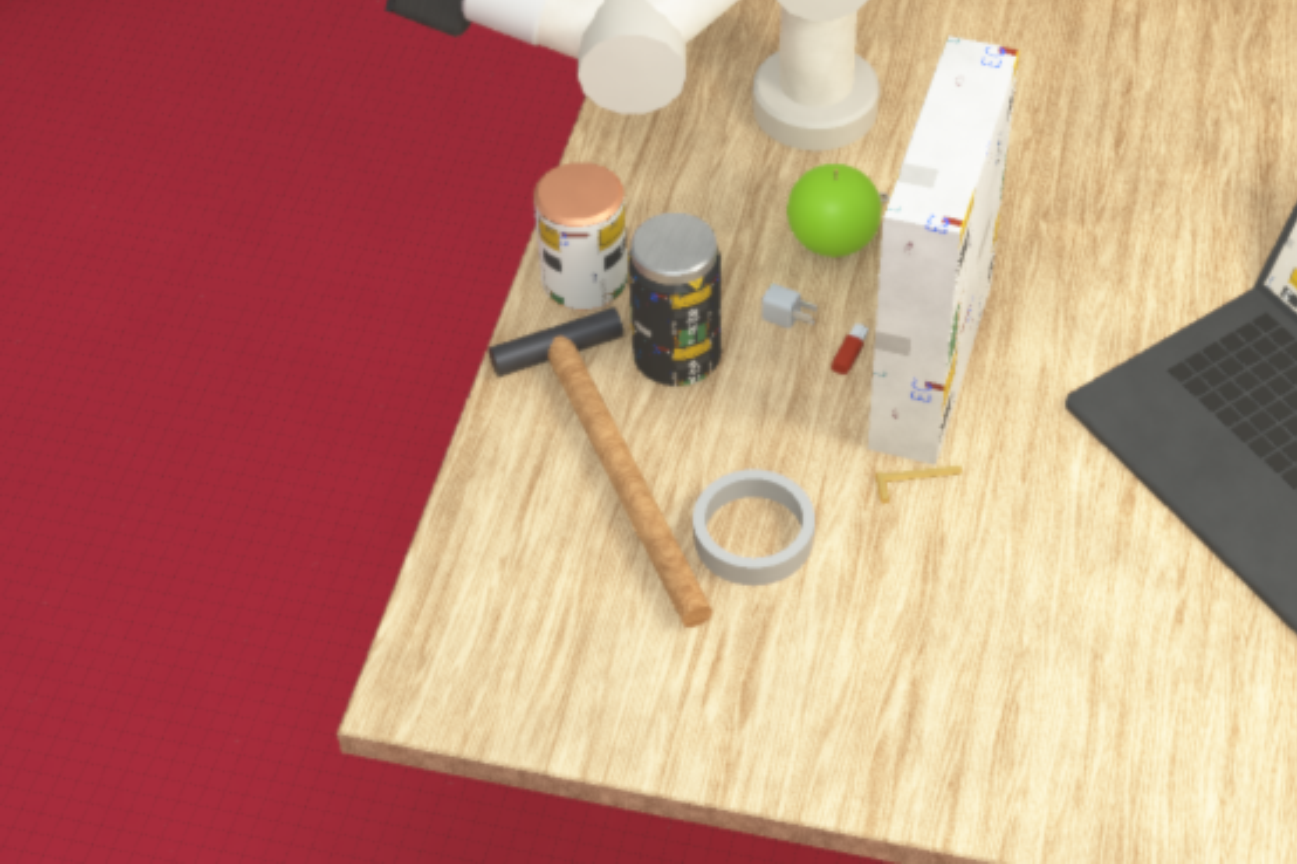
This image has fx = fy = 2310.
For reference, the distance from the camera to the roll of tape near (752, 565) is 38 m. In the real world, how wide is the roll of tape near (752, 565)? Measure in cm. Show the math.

38 m can't be right, so I'll go by the picture.
Depth ≈ 177.5 cm
Opposite edges: (694, 528), (813, 528)
Apparent size = 813 − 694 = 119 px
True size = depth × apparent size / focal length = 177.5 × 119 / 2310 = 9.1 cm
